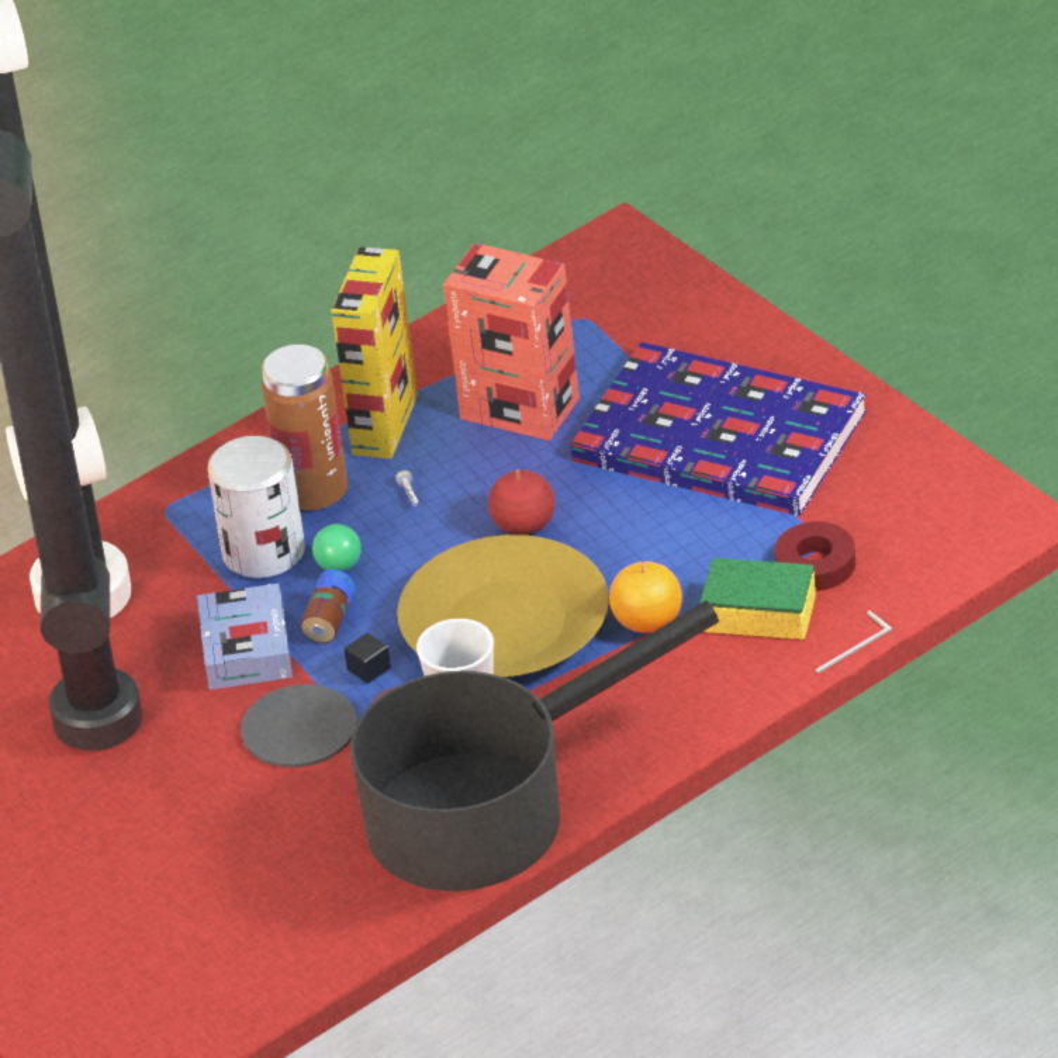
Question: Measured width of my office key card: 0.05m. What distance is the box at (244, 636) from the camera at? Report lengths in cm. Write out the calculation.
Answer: True size ≈ 7.1 cm
Endpoints: (203, 642), (284, 630)
Apparent size = √((284 − 203)² + (642 − 630)²) = 82 px
Focal length ≈ 5730 px
Distance from the camera = focal length × true size / apparent size = 5730 × 7.1 / 82 = 496.1 cm
